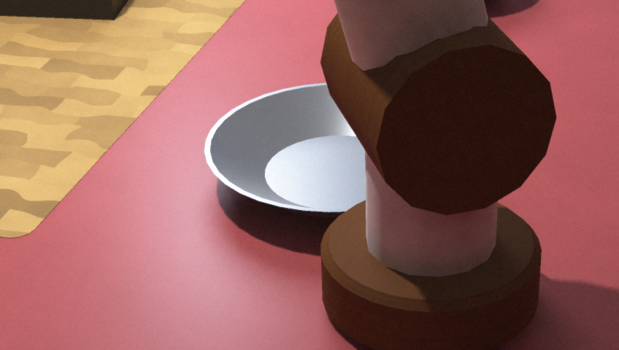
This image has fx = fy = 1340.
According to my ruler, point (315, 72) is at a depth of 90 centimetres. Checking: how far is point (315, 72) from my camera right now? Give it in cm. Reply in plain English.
I'll go with the given 90 centimetres.

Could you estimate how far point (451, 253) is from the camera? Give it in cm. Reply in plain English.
That's 62 centimetres.

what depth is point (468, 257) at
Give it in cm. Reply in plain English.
That's 63 centimetres.

